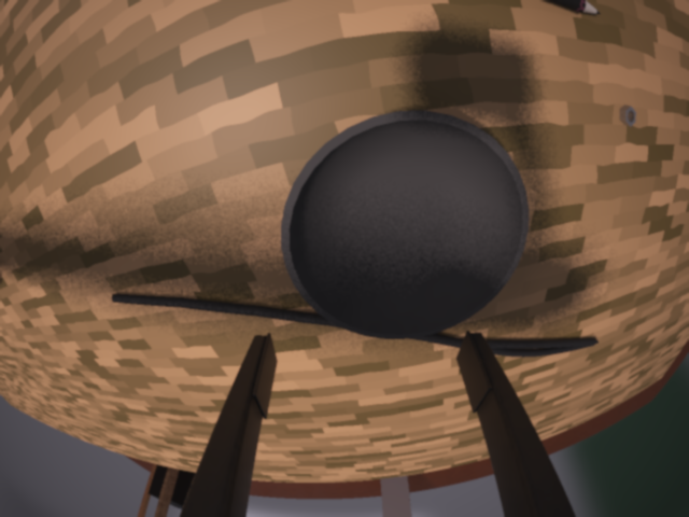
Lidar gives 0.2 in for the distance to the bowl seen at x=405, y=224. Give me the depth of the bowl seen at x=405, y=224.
I think there's been a mix-up: it looks like 4.8 in, not 0.2 in.
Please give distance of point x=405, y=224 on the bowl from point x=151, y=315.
roughly 6.3 in
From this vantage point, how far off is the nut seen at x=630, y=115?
roughly 3.5 in
